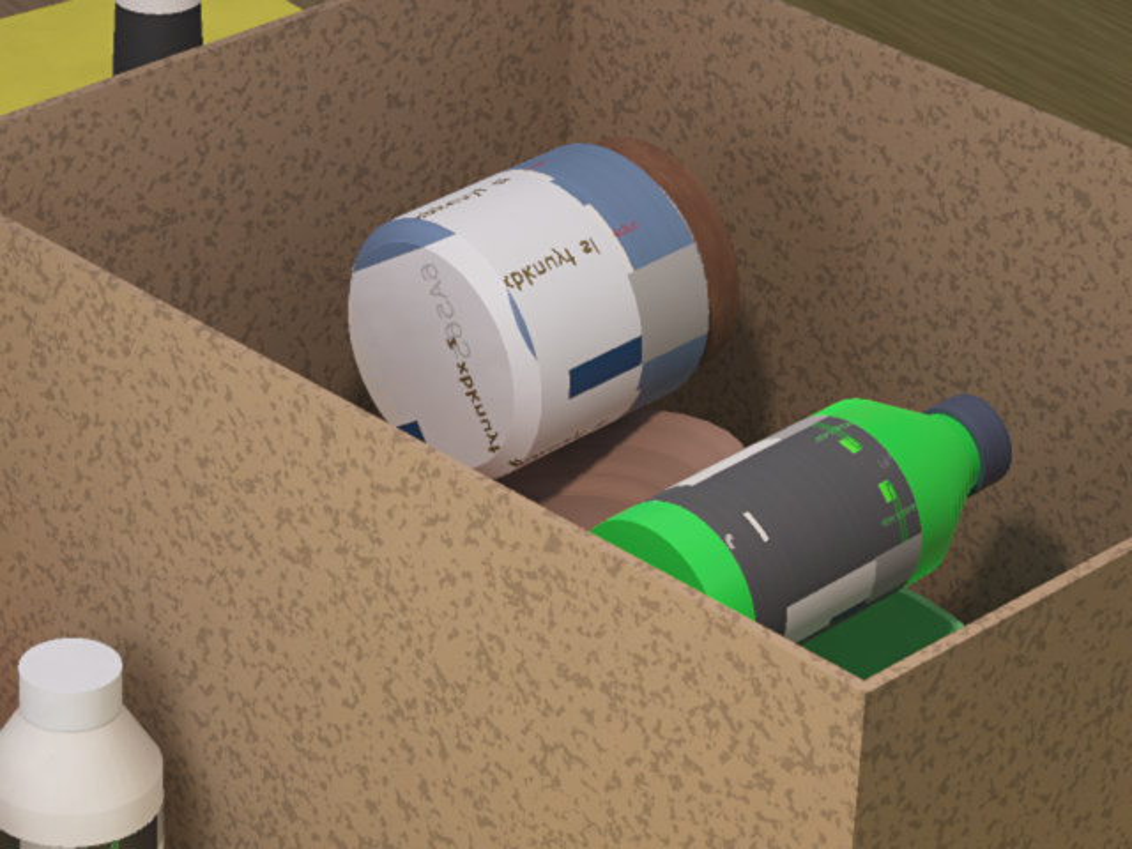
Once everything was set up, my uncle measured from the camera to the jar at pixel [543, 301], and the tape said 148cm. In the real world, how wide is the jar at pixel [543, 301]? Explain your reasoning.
Depth = 148.0 cm (as stated)
Edges: (486, 179), (602, 425)
Size in the image = √((602 - 486)² + (425 - 179)²) = 272 px
Focal length ≈ 4350 px
Actual size = depth · size in the image / focal length = 148.0 · 272 / 4350 = 9.3 cm
